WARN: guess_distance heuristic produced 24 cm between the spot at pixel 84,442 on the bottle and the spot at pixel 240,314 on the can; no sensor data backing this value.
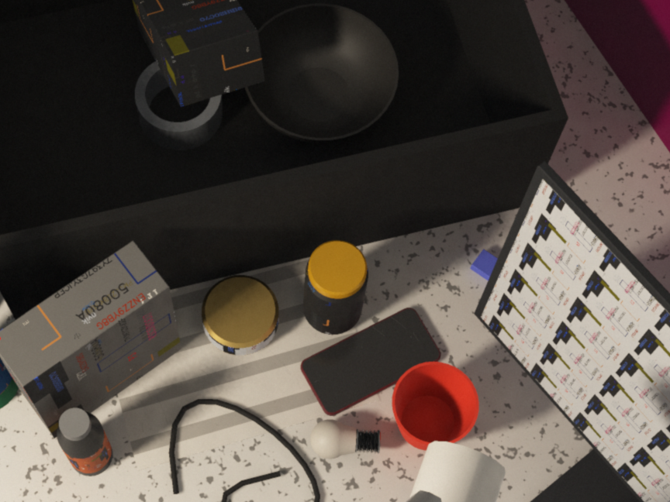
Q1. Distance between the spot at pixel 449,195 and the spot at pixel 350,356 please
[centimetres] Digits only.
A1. 21

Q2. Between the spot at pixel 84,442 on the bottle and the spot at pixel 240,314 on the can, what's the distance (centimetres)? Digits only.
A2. 23

